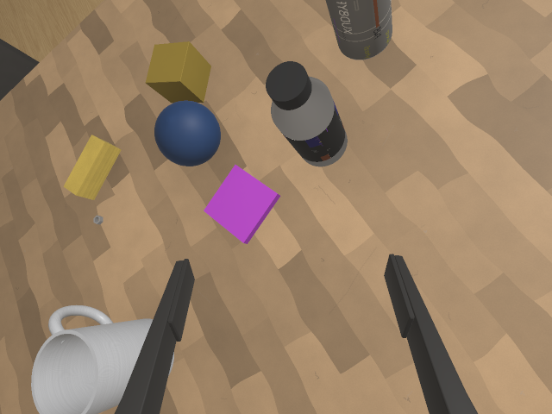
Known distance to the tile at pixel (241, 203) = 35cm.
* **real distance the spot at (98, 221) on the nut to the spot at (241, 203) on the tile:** 19cm
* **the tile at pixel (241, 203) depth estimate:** 35cm
